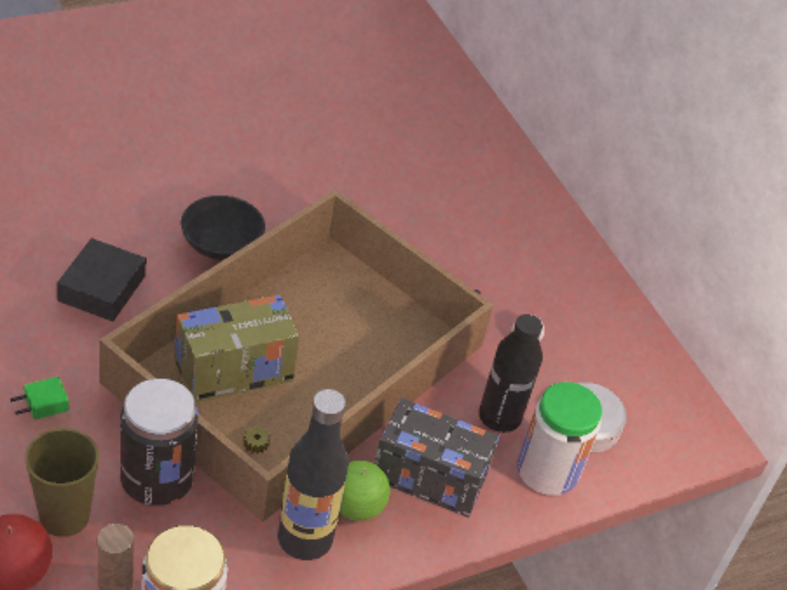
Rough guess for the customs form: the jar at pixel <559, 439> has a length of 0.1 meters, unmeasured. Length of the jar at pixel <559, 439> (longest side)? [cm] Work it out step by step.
Distance ≈ 161.1 cm
Opposite edges: (538, 491), (580, 384)
Size in pixels = sqrt((580 - 538)^2 + (491 - 384)^2) = 115 px
Focal length ≈ 1450 px
Real size = distance * size in pixels / focal length = 161.1 * 115 / 1450 = 12.8 cm
